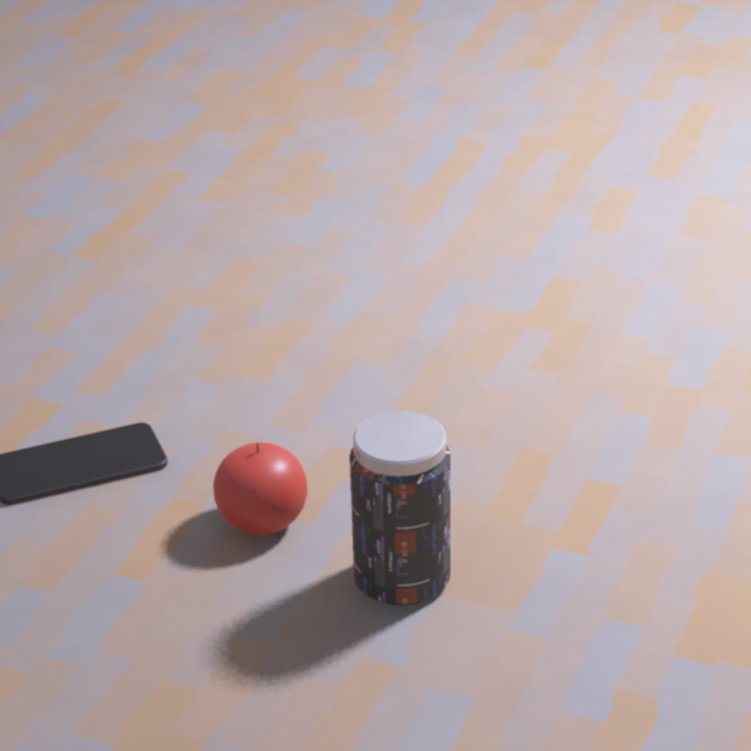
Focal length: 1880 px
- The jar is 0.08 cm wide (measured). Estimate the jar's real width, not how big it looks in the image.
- It looks closer to 0.08 meters, so I'd double-check that 0.08 cm.
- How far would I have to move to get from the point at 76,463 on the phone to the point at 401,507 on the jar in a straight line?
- 0.38 meters
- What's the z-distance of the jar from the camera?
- 1.5 meters
